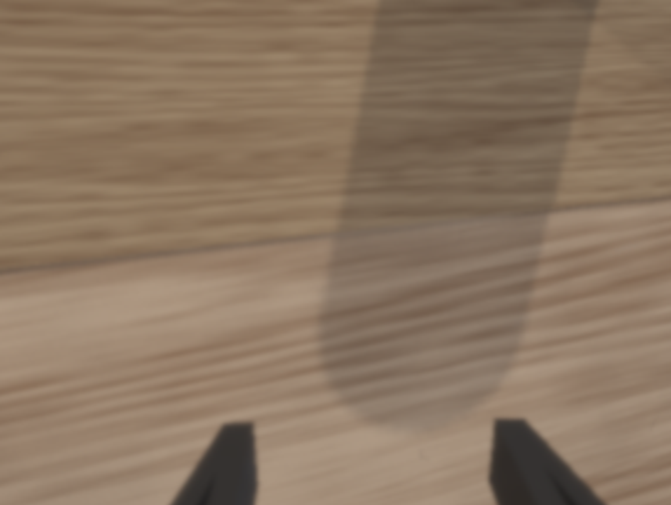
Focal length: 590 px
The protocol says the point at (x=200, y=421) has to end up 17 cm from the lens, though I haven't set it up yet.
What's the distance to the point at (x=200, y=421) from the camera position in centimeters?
13

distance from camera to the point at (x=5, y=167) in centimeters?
11

